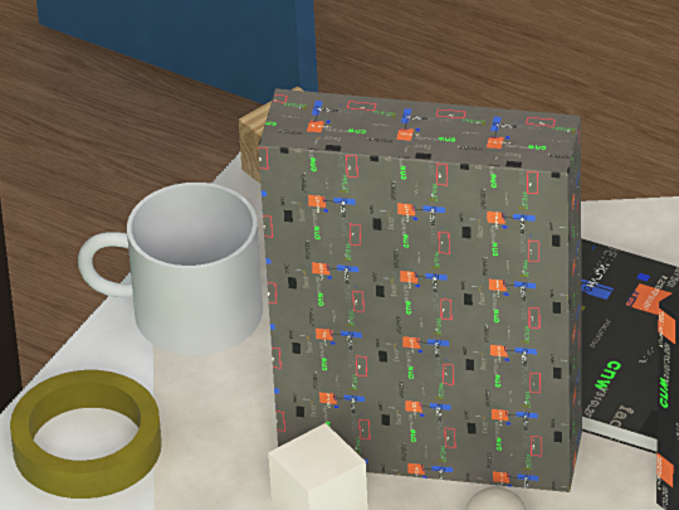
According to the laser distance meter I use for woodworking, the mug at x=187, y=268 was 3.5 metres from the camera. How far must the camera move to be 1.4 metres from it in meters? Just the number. 2.1
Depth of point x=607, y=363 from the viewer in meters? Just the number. 3.51
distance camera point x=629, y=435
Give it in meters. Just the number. 3.46
